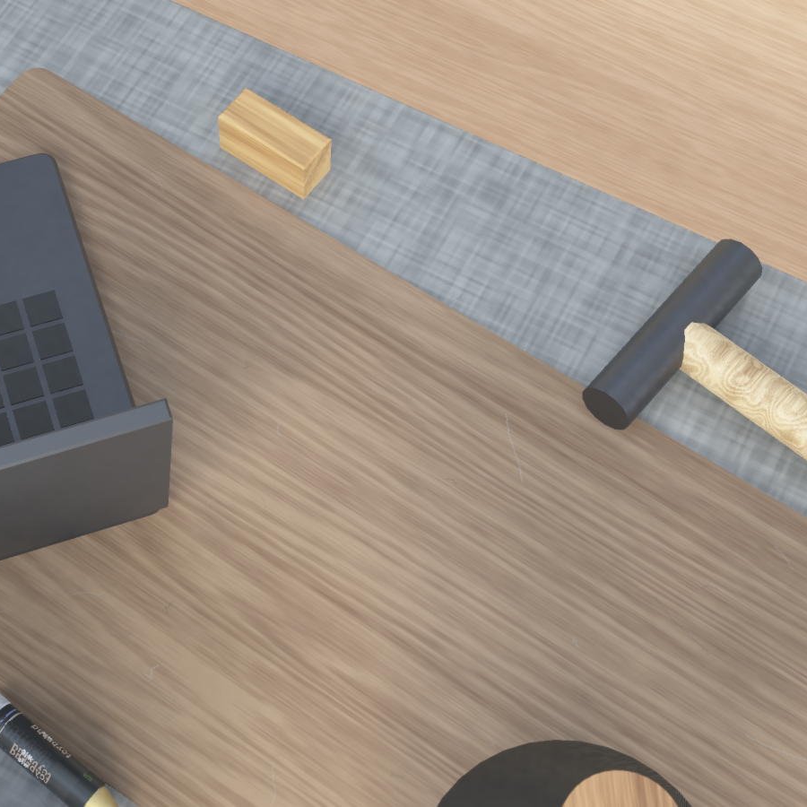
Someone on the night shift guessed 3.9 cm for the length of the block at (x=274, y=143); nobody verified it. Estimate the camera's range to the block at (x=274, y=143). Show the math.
True size ~ 6.1 cm
Edges: (223, 111), (326, 174)
Size in the image = sqrt((326 - 223)**2 + (174 - 111)**2) = 121 px
Focal length ~ 1640 px
Distance = focal length * true size / size in the image = 1640 * 6.1 / 121 = 82.7 cm
